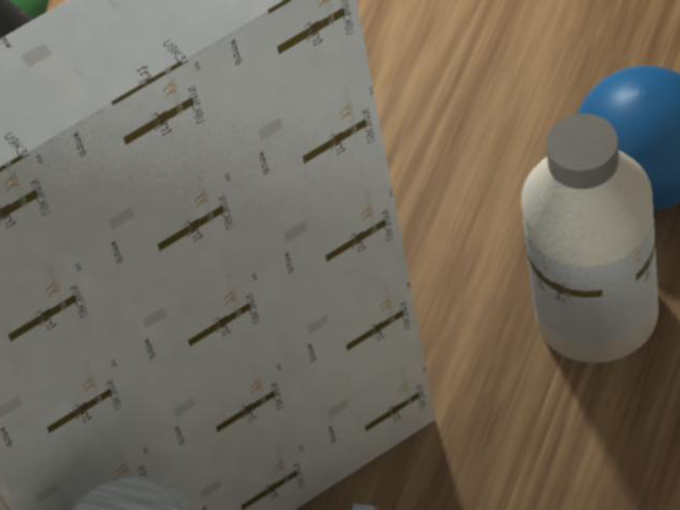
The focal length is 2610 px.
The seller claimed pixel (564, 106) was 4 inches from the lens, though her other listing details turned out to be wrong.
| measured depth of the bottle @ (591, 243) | 43.4 inches. |
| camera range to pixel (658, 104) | 46.2 inches. |
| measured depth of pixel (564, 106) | 49.7 inches. |
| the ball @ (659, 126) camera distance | 46.1 inches. |
